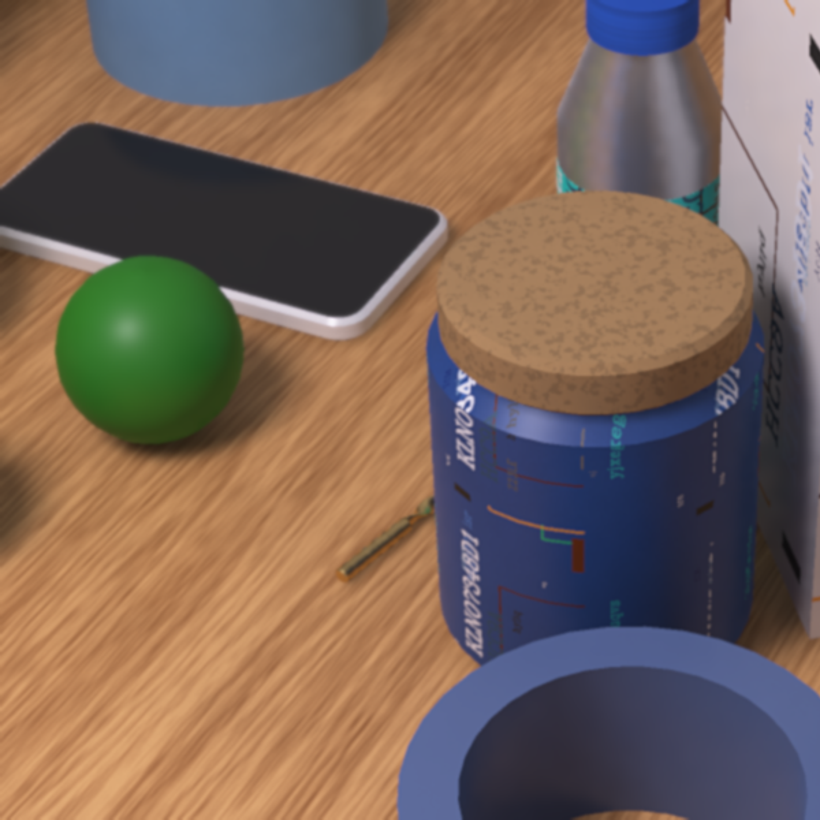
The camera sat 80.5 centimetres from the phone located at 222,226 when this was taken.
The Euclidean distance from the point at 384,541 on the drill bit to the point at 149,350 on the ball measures 8.3 centimetres.
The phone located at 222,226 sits 80.5 centimetres from the camera.
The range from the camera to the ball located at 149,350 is 69.8 centimetres.
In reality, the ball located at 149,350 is 5.1 centimetres wide.
